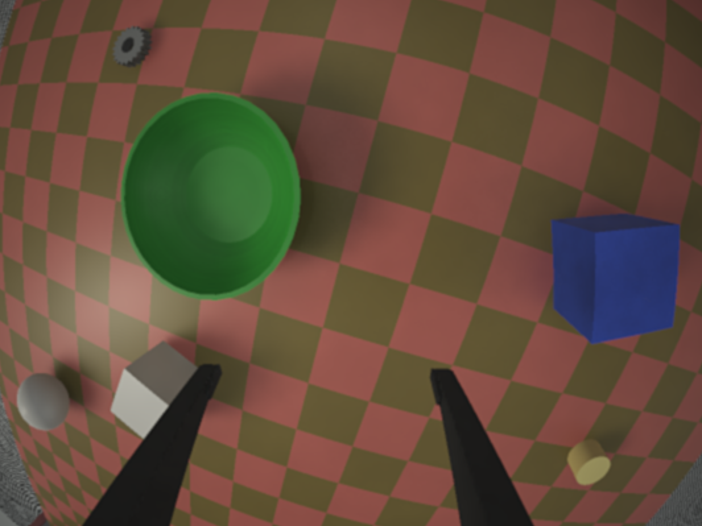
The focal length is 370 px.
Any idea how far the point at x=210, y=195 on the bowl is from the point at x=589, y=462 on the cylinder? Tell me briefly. Roughly 31.2 cm in a straight line.
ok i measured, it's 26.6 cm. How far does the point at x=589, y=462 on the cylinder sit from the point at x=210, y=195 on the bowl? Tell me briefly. 26.6 cm, as you mentioned.
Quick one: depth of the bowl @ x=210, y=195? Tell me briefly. 18.1 cm.
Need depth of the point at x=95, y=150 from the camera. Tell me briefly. That's 18.9 cm.
